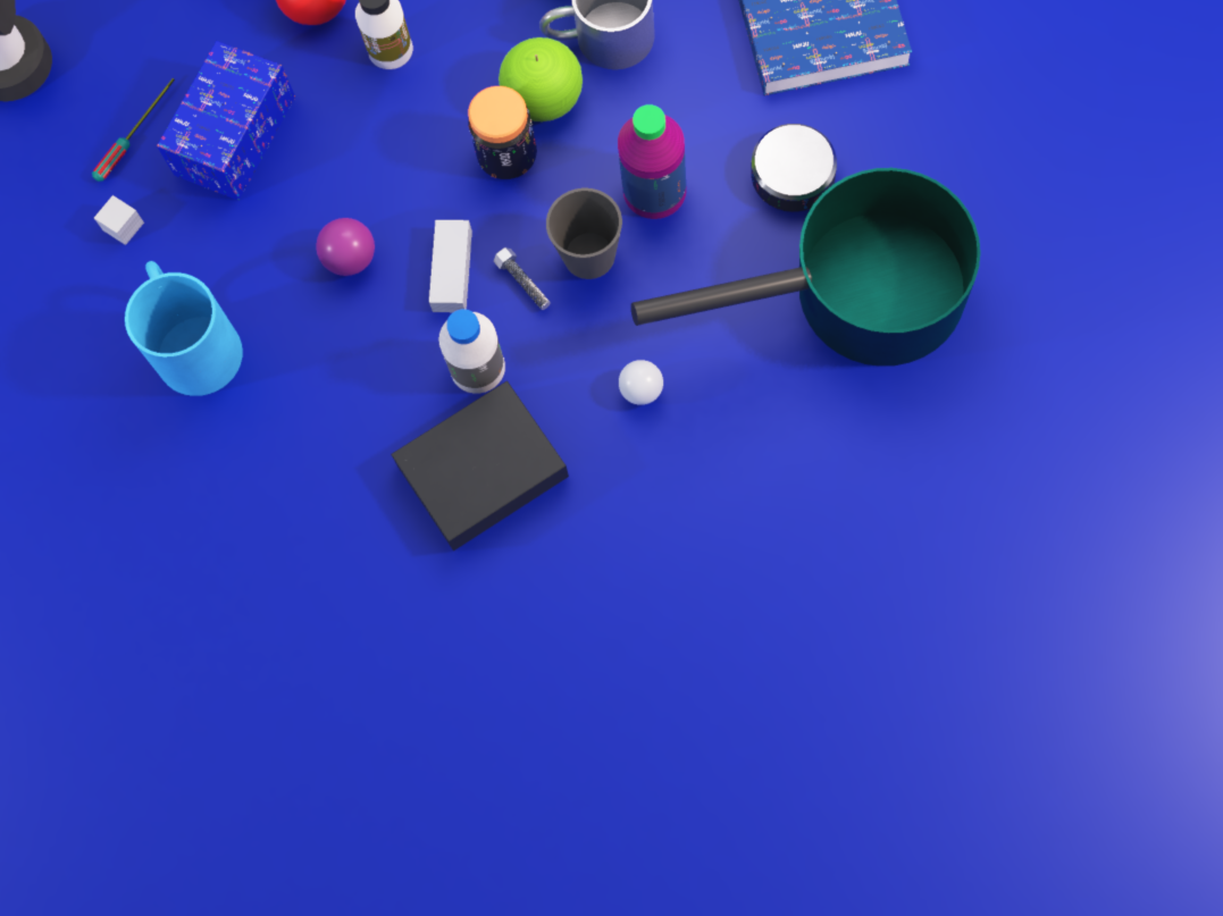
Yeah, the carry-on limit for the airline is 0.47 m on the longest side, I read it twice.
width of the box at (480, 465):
0.13 m.
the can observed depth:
1.93 m.
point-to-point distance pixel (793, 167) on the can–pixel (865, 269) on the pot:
0.12 m.
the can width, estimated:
0.08 m.
